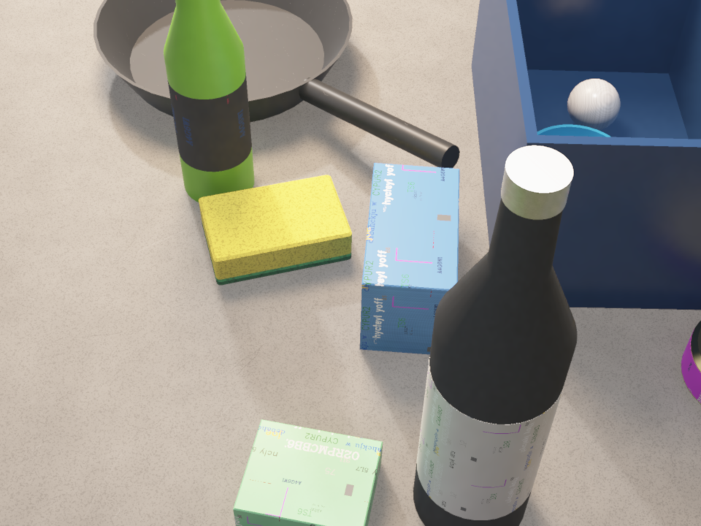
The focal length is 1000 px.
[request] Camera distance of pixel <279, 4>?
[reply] Estimated at 102.1 cm.
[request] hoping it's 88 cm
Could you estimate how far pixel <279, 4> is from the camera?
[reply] Estimated at 102.1 cm.
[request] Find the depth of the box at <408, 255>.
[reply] About 70.4 cm.
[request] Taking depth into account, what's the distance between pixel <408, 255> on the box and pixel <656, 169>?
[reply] Looks like 17.8 cm.
